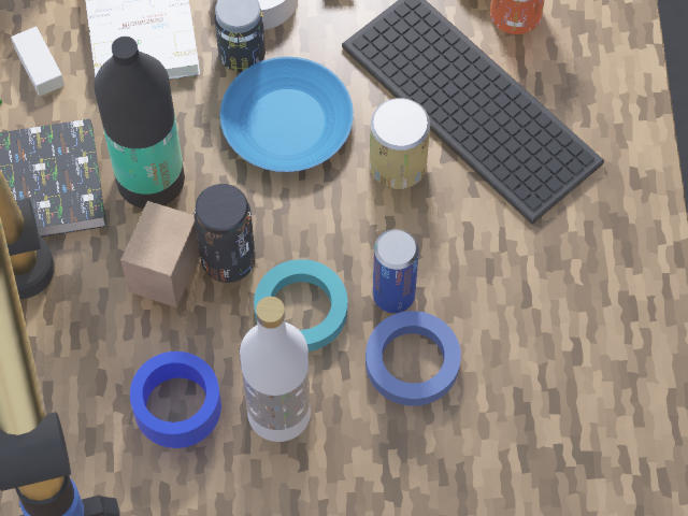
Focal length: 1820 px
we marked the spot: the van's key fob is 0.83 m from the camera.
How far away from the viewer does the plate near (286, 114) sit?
Depth: 2.37 m.

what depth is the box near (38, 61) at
About 2.38 m.

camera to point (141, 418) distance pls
Estimated at 2.14 m.

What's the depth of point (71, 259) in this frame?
Roughly 2.28 m.

